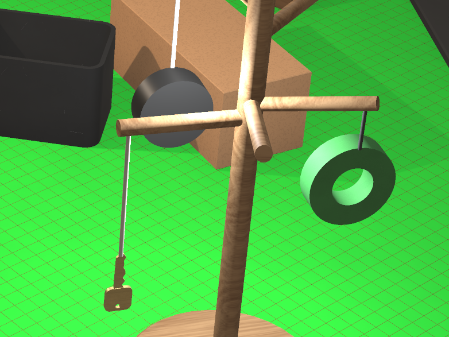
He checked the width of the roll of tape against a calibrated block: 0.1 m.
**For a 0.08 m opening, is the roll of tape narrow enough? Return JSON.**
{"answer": false}

